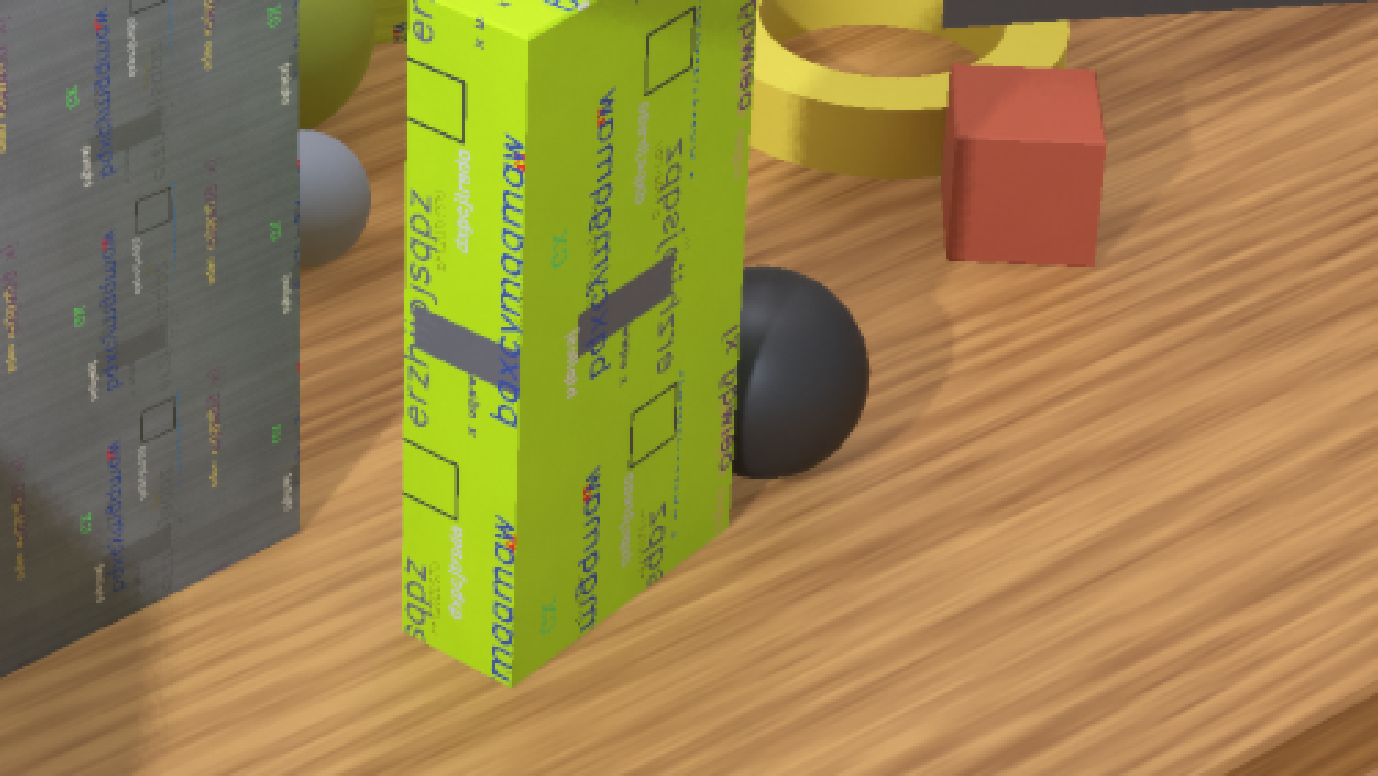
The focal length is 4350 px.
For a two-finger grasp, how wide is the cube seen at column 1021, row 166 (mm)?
45
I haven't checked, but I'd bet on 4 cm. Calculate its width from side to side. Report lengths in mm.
45
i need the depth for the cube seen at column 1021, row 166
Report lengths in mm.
1246
